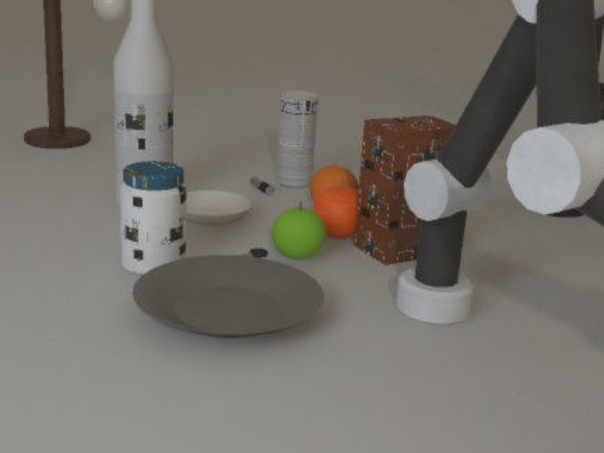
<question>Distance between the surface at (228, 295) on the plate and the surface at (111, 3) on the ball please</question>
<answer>The segment joining the surface at (228, 295) on the plate and the surface at (111, 3) on the ball has a length of 0.72 meters.</answer>
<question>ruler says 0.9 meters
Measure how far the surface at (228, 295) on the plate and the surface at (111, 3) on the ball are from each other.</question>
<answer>A straight line from the surface at (228, 295) on the plate to the surface at (111, 3) on the ball would be 0.9 meters long.</answer>
